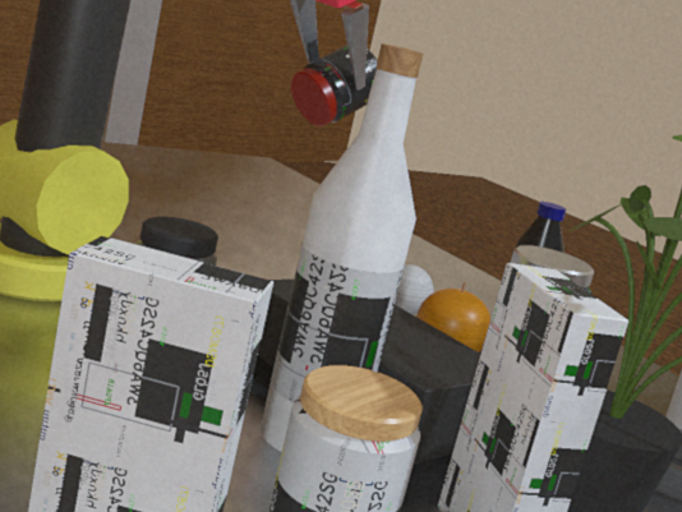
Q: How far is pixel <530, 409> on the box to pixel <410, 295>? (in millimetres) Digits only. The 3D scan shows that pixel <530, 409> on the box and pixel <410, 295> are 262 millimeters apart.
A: 262
